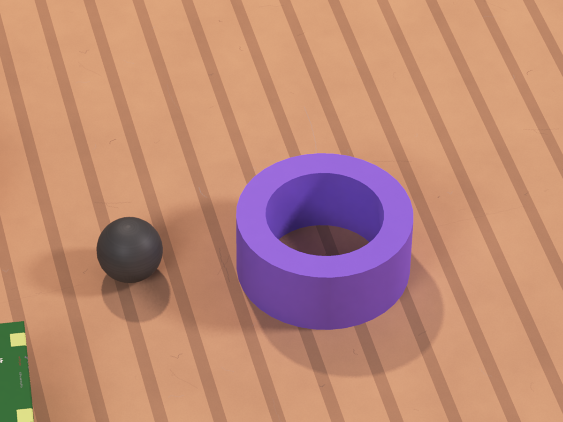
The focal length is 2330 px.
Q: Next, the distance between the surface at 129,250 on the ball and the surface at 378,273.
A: 0.5 ft
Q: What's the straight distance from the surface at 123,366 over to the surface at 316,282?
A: 0.4 ft
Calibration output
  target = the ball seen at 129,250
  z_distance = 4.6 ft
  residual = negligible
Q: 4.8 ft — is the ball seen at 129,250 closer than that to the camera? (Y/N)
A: Y
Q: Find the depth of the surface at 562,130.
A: 5 ft
